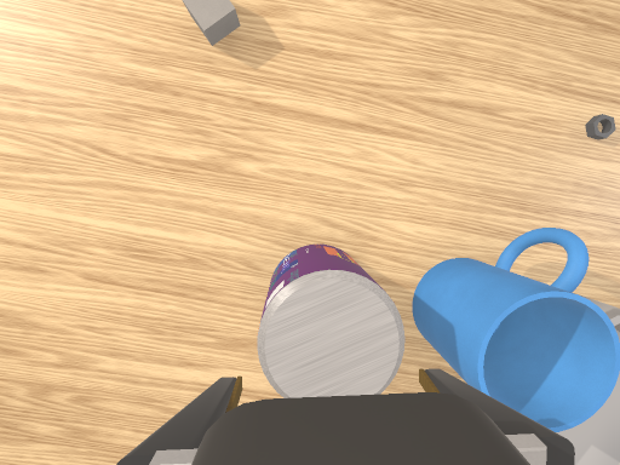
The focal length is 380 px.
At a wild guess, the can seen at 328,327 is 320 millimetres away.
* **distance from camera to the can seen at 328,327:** 182 millimetres
